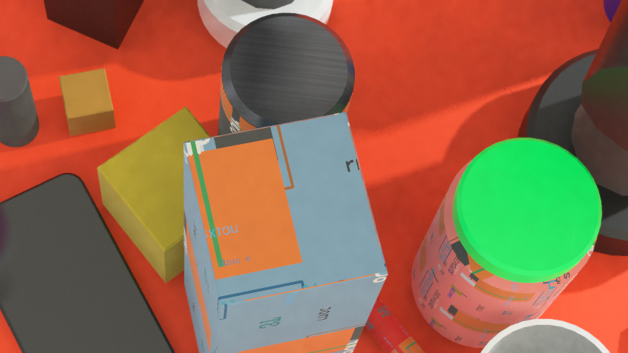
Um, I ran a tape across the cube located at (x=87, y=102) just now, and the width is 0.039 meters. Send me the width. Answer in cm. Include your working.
Actual size = 3.9 cm (given)
There's nothing to calculate: the width is 3.9 cm.
